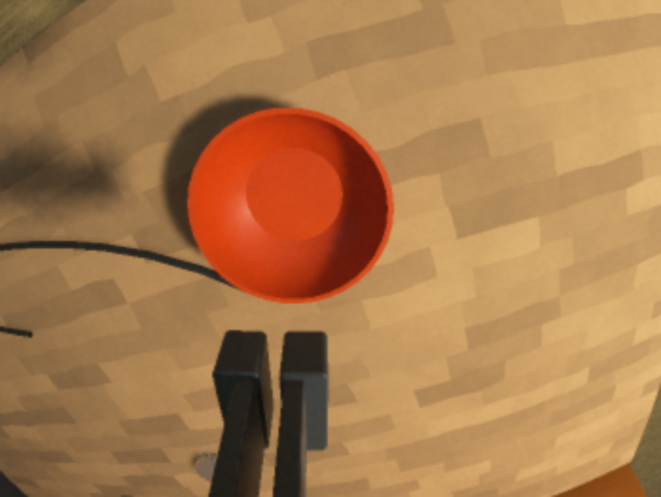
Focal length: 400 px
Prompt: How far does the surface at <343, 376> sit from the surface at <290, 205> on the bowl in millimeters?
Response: 141 mm.

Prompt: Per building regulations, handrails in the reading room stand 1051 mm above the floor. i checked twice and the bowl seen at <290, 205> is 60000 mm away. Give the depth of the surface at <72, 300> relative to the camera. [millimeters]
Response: 266 mm.

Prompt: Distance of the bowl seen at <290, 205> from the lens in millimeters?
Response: I think there's been a mix-up: it looks like 231 mm, not 60000 mm.

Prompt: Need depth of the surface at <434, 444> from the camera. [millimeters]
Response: 331 mm.

